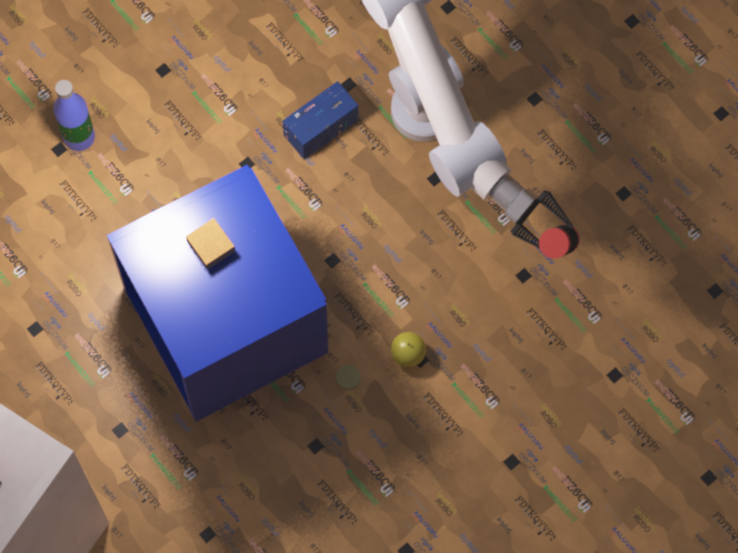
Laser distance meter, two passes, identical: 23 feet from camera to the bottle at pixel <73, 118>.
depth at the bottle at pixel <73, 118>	23 feet
